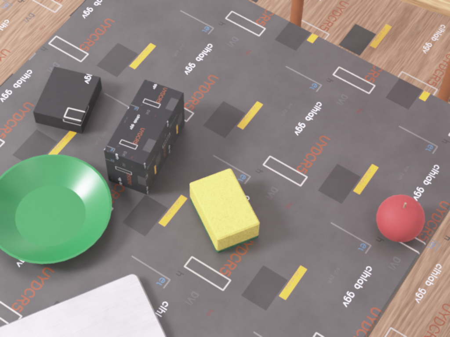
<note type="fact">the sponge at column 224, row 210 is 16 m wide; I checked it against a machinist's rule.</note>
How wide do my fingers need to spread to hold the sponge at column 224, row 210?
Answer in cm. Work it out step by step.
16 m can't be right, so I'll go by the picture.
Distance ≈ 129.6 cm
Edge pixels: (201, 221), (246, 199)
Apparent span = sqrt((246 - 201)^2 + (221 - 199)^2) = 50 px
Focal length ≈ 1020 px
Real span = distance * apparent span / focal length = 129.6 * 50 / 1020 = 6.4 cm
